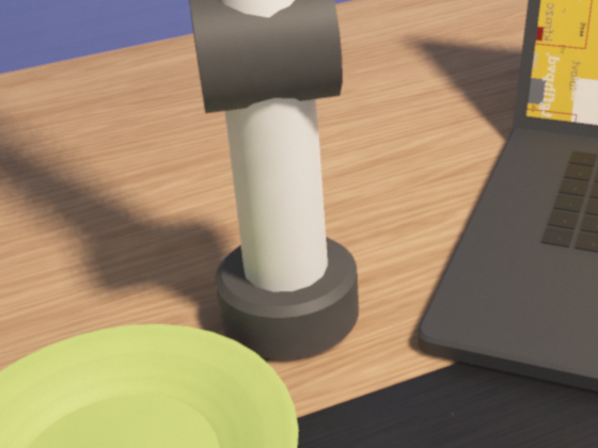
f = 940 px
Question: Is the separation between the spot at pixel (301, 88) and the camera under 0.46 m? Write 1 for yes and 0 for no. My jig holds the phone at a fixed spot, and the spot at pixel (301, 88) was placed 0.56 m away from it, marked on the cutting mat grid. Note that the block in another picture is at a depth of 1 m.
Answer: 0

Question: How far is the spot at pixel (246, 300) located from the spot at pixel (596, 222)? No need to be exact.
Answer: It comes to 0.29 m.

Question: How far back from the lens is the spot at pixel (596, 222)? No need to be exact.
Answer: The depth is 0.74 m.

